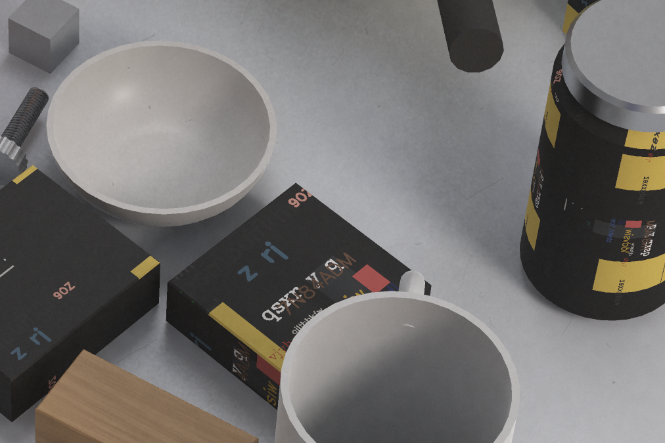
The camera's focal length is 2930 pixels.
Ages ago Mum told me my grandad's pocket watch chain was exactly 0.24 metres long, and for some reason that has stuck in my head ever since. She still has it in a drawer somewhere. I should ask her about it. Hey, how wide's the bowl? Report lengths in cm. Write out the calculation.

Distance ≈ 126.8 cm
Edge pixels: (47, 133), (276, 133)
Size in the image = 276 - 47 = 229 px
Physical size = distance · size in the image / focal length = 126.8 · 229 / 2930 = 9.9 cm
